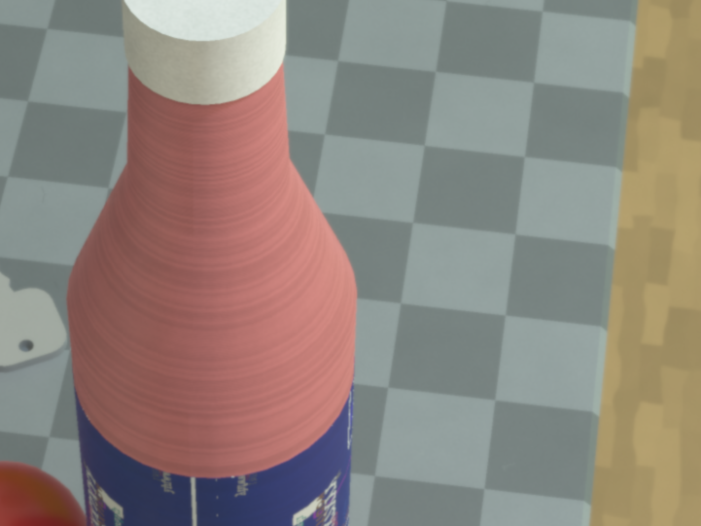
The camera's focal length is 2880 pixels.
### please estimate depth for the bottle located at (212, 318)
Around 57 cm.

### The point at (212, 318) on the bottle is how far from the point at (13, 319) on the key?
I get 20 cm.

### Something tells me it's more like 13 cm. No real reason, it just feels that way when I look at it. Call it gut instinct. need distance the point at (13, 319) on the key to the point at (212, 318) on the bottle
Around 20 cm.

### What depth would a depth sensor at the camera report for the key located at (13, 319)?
I'd say 76 cm.

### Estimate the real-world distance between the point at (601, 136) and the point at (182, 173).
Close to 29 cm.

